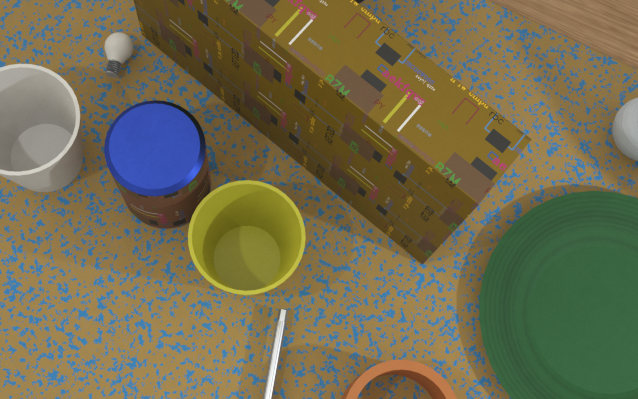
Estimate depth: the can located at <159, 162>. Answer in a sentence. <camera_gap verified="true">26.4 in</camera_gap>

You said it's 26.4 in.

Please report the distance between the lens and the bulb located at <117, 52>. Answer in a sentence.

It's 30.9 in away.

